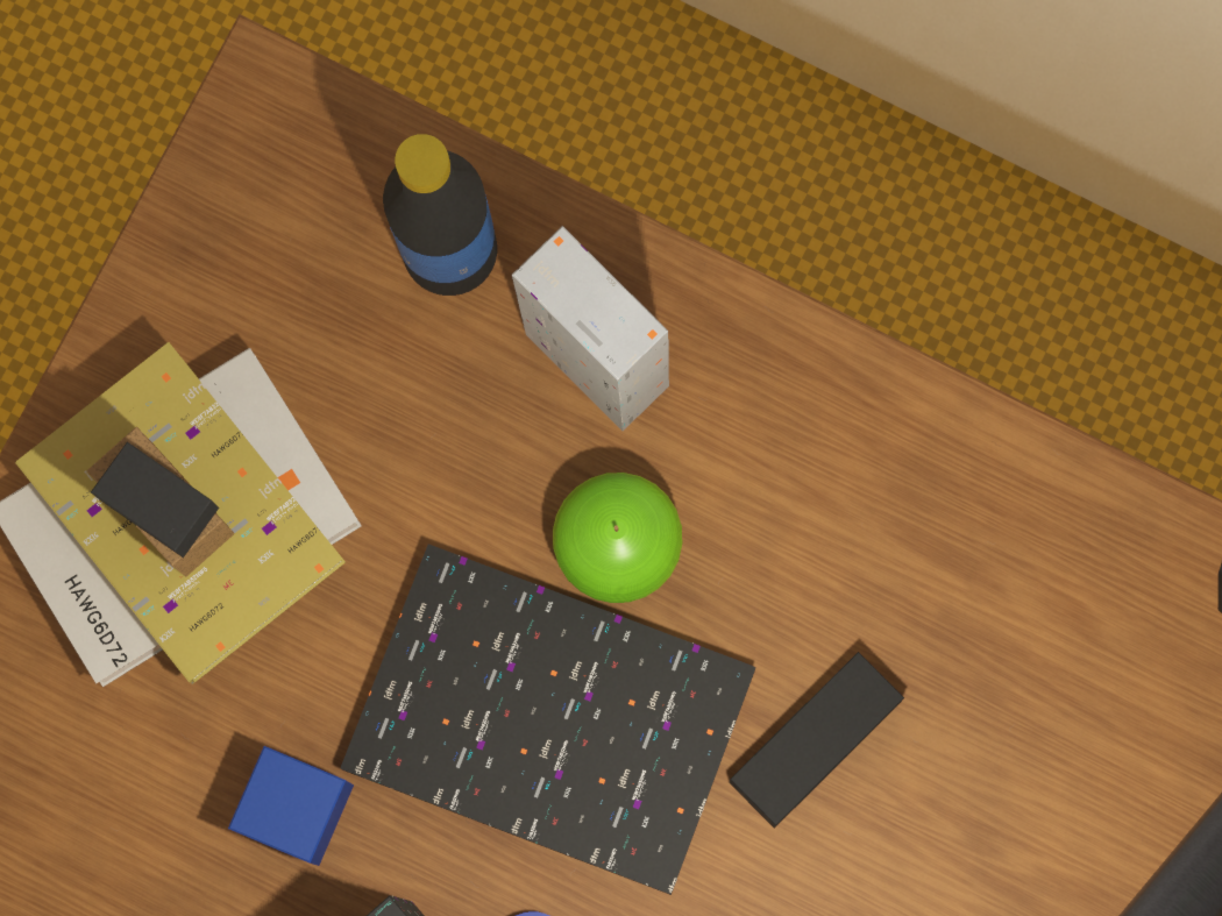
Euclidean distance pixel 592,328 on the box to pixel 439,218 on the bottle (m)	0.11
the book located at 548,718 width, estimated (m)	0.15
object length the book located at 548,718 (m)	0.21
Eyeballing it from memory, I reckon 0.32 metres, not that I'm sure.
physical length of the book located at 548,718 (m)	0.21
